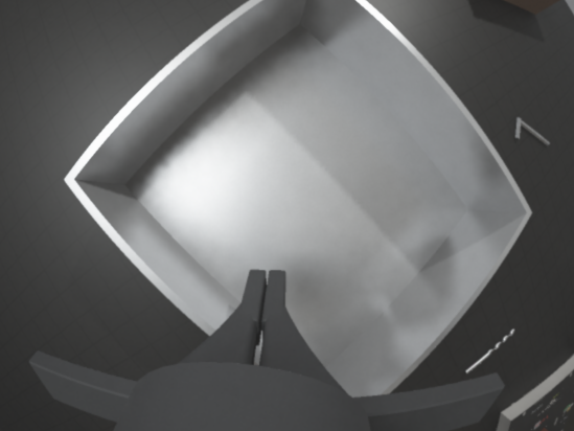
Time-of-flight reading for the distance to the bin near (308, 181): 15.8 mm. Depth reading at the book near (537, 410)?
around 17.8 centimetres
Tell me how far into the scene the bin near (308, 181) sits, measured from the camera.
It looks closer to 15.8 centimetres, so I'd double-check that 15.8 mm.
